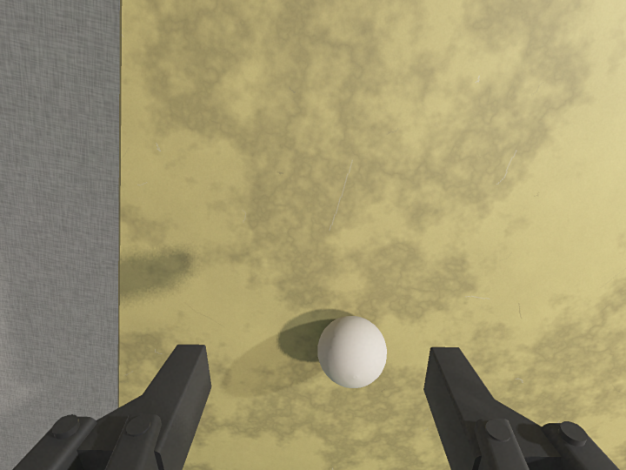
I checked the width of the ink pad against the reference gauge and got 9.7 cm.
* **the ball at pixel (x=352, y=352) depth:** 20.3 cm.
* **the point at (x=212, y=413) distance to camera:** 27.7 cm.
